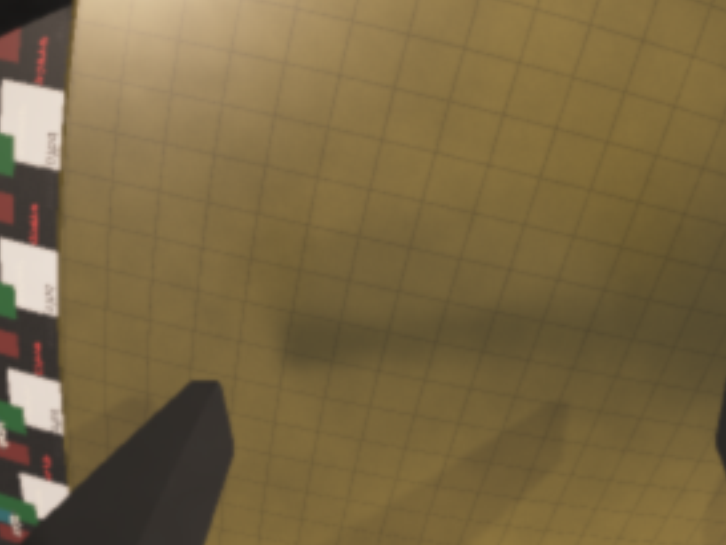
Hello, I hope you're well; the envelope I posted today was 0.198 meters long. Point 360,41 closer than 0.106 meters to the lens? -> no
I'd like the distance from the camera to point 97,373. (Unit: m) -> 0.181 meters
